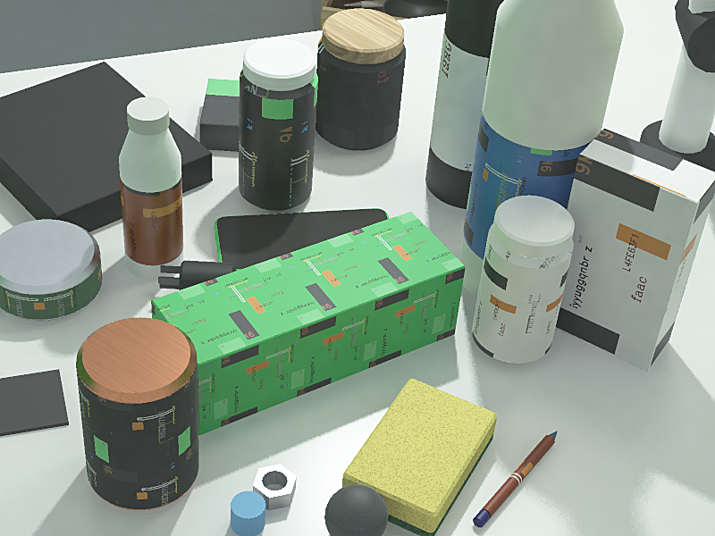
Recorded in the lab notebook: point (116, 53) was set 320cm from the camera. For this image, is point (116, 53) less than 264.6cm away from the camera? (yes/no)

No

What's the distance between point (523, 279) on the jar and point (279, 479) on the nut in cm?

~25.1cm

